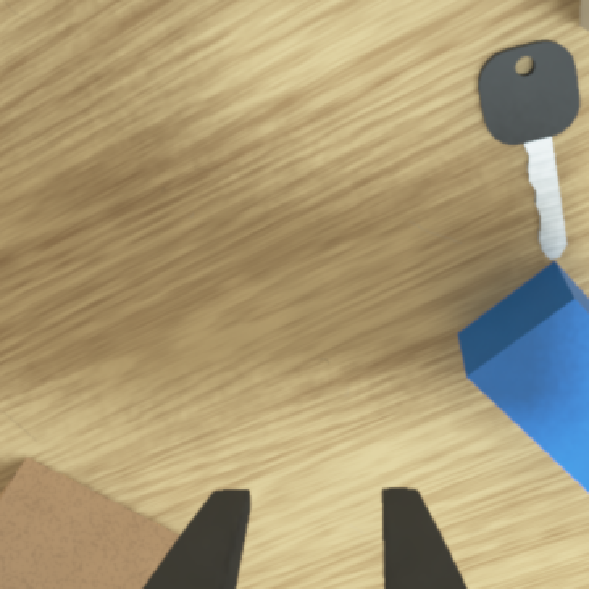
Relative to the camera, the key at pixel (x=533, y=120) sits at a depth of 14.7cm.
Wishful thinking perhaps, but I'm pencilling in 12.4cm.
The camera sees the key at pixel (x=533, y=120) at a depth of 14.7cm.
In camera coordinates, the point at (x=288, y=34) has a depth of 14.7cm.
